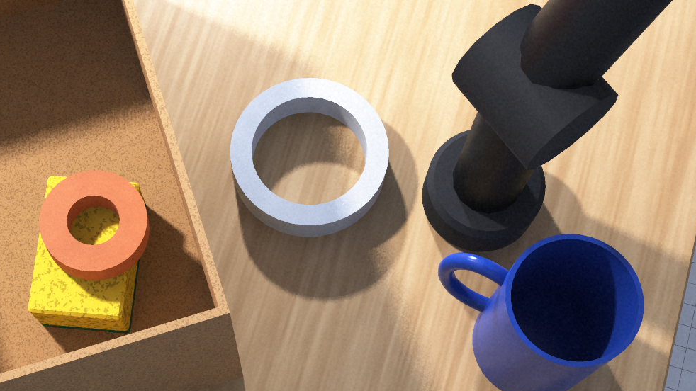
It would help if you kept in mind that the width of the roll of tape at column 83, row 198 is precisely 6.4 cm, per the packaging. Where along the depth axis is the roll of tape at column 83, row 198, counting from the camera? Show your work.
Actual size ≈ 6.4 cm (as stated)
Opposite edges: (47, 249), (142, 201)
Apparent size = √((142 − 47)² + (249 − 201)²) = 106 px
Focal length ≈ 1080 px
Distance from the camera = focal length × actual size / apparent size = 1080 × 6.4 / 106 = 65.2 cm
